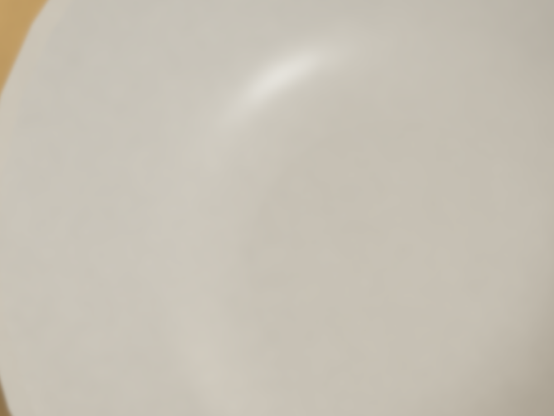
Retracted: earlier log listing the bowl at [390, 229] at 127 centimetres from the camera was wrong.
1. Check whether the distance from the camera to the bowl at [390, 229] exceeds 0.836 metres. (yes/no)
no
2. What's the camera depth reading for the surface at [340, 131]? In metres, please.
0.243 metres
